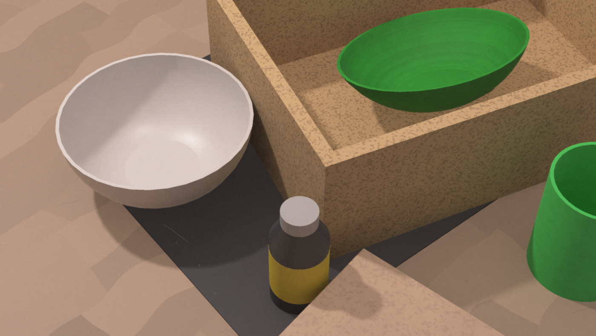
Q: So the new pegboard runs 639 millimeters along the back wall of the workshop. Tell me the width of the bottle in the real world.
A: 47 millimeters.
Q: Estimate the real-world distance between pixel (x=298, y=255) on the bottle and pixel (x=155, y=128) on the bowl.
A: 256 millimeters.
